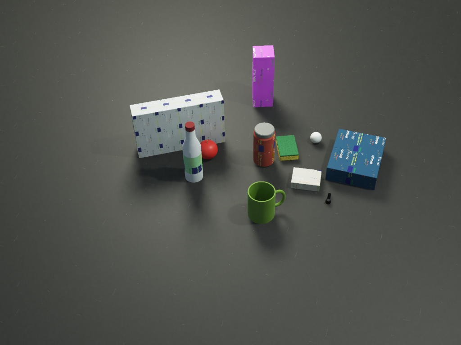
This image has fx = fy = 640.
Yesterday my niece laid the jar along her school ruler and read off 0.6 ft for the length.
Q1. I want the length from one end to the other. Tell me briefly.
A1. 0.6 ft end to end.

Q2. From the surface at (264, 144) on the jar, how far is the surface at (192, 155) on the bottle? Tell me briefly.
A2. 0.9 ft

